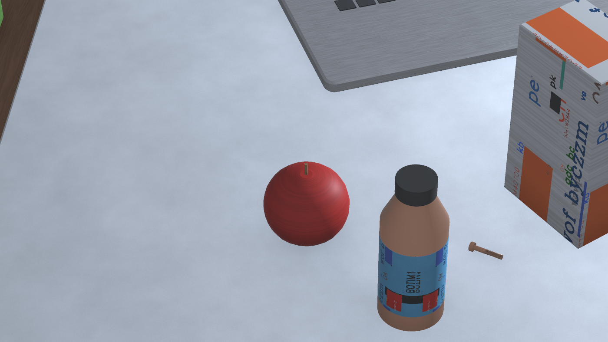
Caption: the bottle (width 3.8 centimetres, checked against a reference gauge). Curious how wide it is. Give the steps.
Real size = 3.8 cm (your figure)
Answer: 3.8 cm
